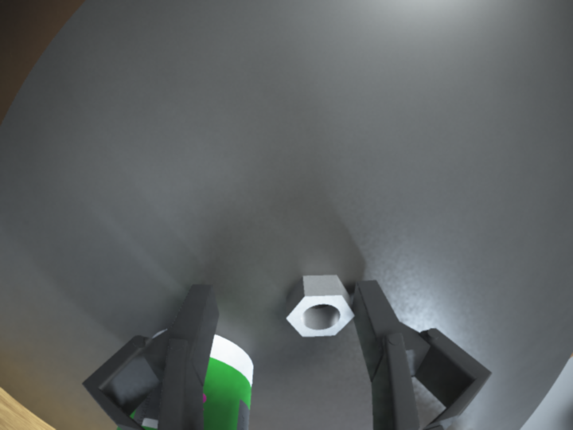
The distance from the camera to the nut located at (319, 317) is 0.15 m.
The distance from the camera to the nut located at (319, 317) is 0.15 m.
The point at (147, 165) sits 0.12 m from the camera.
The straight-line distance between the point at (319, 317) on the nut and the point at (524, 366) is 0.35 m.
